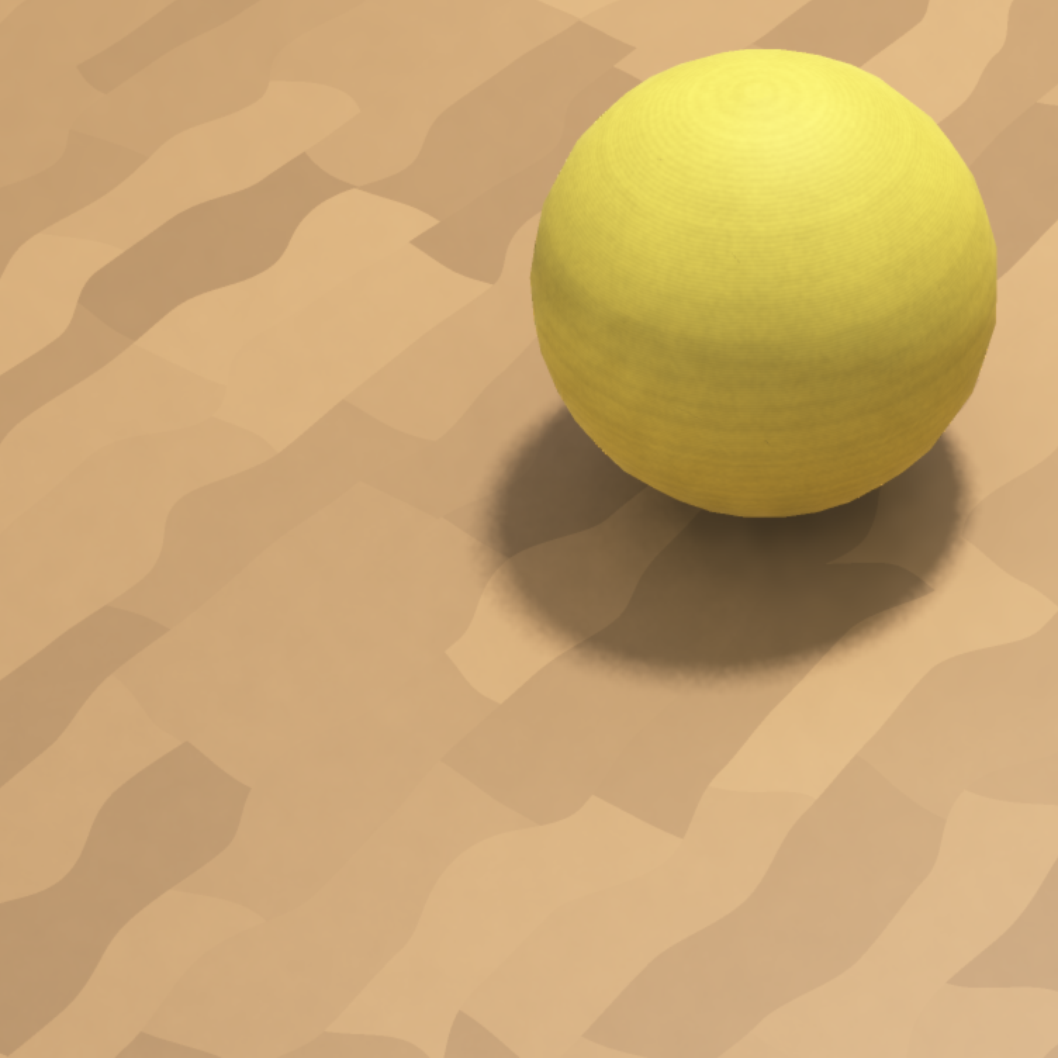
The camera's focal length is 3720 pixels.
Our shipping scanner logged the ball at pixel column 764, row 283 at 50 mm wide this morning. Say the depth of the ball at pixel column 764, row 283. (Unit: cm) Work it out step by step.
True span = 5.0 cm (your figure)
Endpoints: (531, 283), (995, 283)
Span in pixels = 995 − 531 = 464 px
Depth = focal length × true span ÷ span in pixels = 3720 × 5.0 ÷ 464 = 40.1 cm
